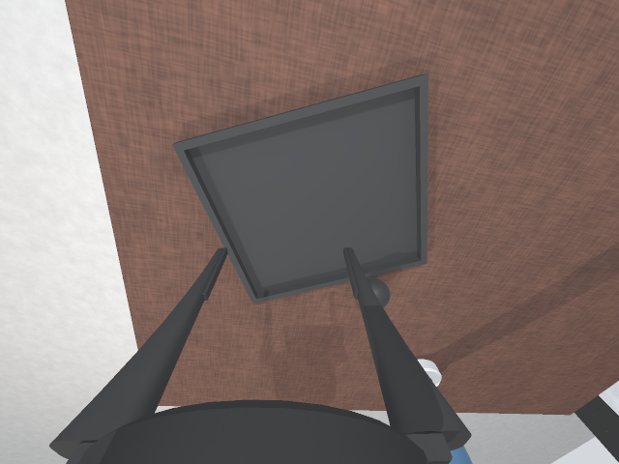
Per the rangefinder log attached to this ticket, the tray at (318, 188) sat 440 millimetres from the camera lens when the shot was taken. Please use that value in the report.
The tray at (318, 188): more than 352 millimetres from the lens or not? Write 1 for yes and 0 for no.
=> 1
